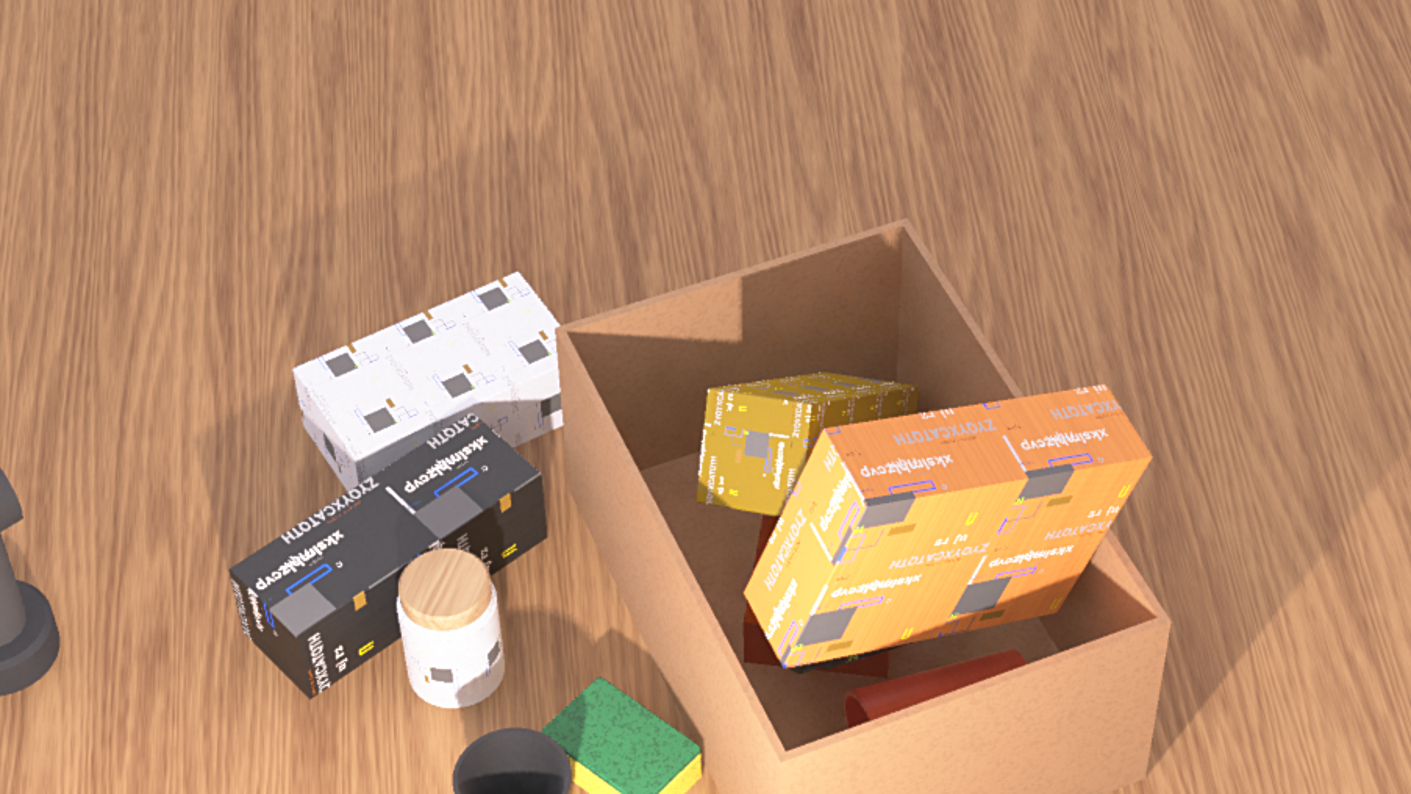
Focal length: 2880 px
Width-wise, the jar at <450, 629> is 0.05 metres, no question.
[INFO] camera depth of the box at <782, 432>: 1.45 metres.
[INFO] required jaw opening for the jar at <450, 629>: 0.05 metres.
